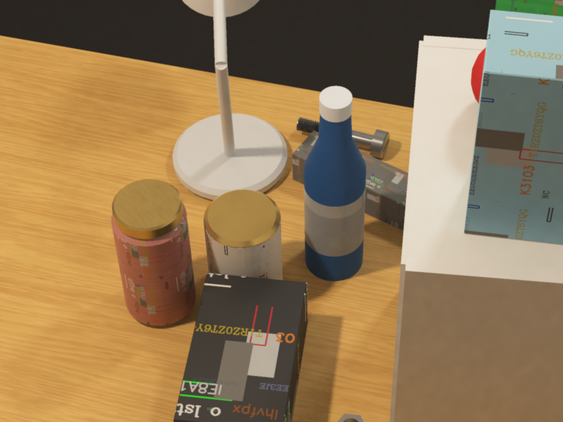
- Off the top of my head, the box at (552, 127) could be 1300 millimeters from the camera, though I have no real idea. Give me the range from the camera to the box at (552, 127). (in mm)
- Around 871 millimeters
